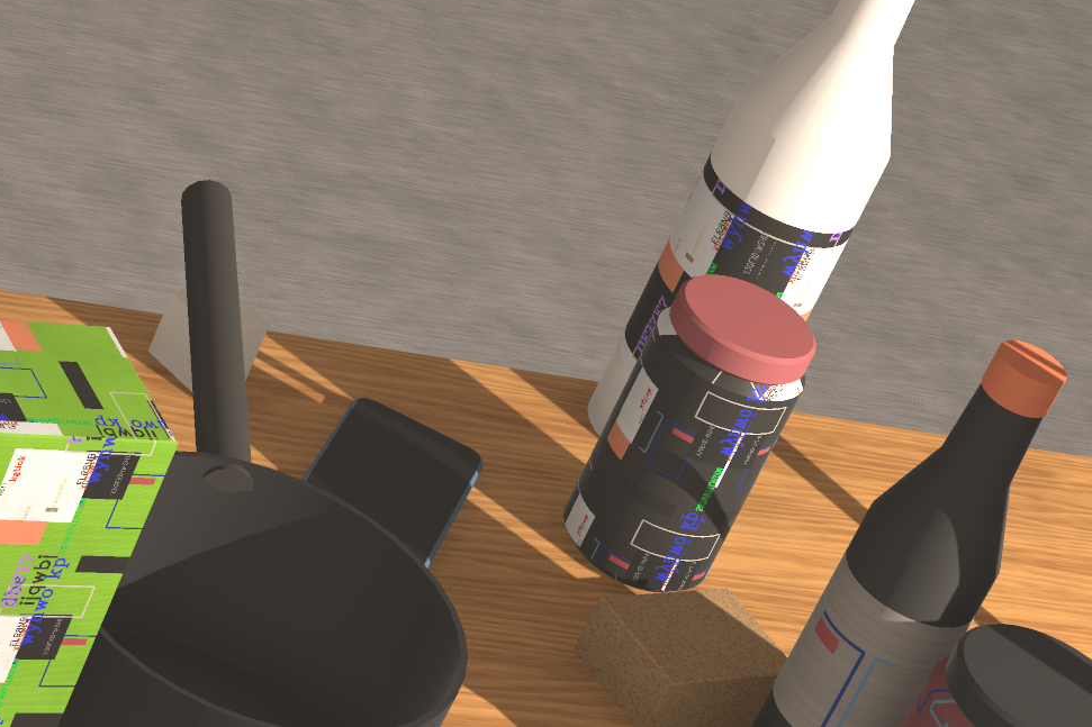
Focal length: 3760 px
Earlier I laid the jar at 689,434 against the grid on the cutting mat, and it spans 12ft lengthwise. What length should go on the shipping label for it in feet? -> 12ft can't be right. It looks like about 0.5ft.
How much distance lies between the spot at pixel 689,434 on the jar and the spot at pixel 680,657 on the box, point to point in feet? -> 0.3ft.
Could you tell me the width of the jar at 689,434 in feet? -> 0.2ft.
